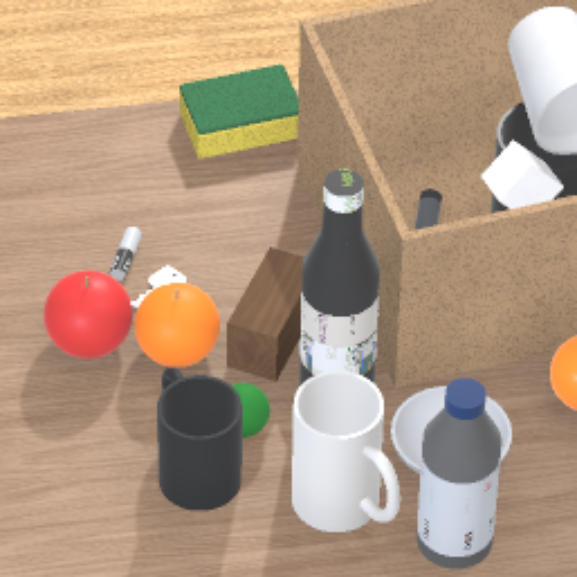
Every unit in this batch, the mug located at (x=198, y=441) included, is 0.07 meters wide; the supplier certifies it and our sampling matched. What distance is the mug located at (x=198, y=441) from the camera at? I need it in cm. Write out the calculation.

Actual span ~ 7.0 cm (as stated)
Opposite edges: (158, 438), (241, 438)
Apparent span = 241 - 158 = 83 px
Focal length ~ 3440 px
Depth = focal length * actual span / apparent span = 3440 * 7.0 / 83 = 290.1 cm
